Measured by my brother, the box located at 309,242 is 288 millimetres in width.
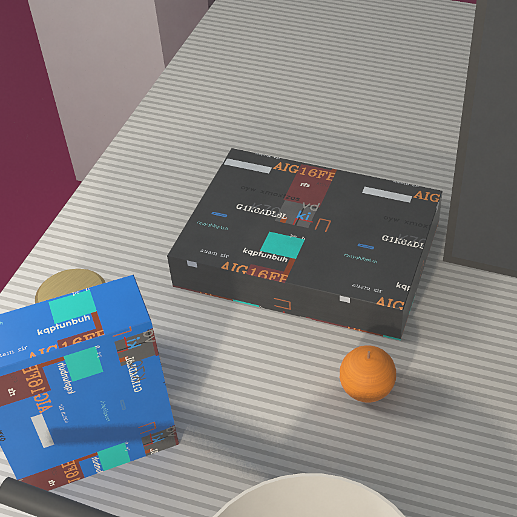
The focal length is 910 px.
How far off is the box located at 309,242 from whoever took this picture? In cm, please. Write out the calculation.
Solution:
Actual size ~ 28.8 cm (given)
Edge pixels: (193, 211), (424, 266)
Size in the image = sqrt((424 - 193)**2 + (266 - 211)**2) = 237 px
Depth = focal length * actual size / size in the image = 910 * 28.8 / 237 = 110.6 cm
